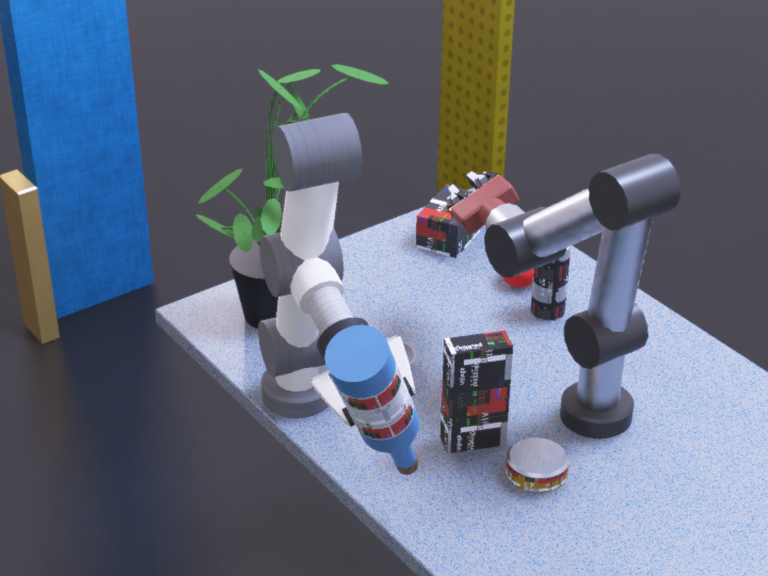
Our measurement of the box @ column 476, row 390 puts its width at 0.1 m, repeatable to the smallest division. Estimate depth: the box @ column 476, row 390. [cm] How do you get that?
Physical size = 10.0 cm (given)
Edges: (441, 390), (509, 393)
Size in the image = sqrt((509 - 441)^2 + (393 - 390)^2) = 68 px
Focal length: about 1550 px
Depth = focal length * physical size / size in the image = 1550 * 10.0 / 68 = 227.9 cm
